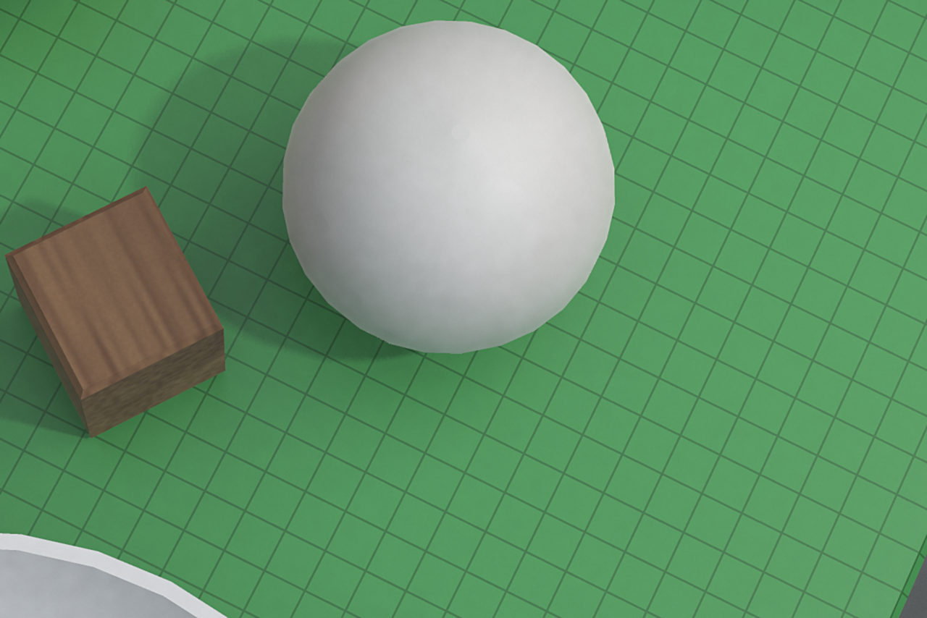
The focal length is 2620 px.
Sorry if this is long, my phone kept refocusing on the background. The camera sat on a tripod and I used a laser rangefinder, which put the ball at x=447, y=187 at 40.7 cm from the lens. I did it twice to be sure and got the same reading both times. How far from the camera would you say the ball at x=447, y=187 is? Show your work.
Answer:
Depth ≈ 40.7 cm, as given
Answer: 40.7 cm
